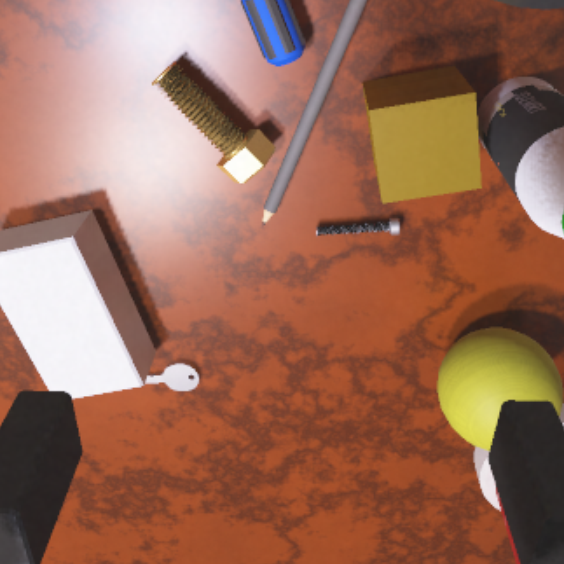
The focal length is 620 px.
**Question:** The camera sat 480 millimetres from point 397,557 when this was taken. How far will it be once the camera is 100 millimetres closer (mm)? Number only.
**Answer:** 380

